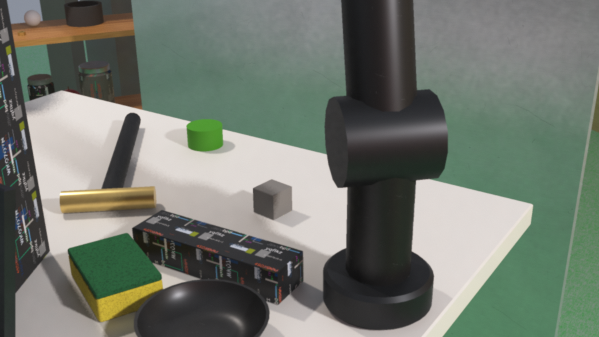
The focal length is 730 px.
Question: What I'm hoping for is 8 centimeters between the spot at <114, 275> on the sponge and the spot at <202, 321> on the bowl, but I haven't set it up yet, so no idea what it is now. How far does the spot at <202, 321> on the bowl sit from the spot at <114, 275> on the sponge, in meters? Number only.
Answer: 0.095

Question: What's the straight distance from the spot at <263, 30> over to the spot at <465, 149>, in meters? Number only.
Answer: 0.407

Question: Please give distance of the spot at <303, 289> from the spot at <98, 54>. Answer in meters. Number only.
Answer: 1.635

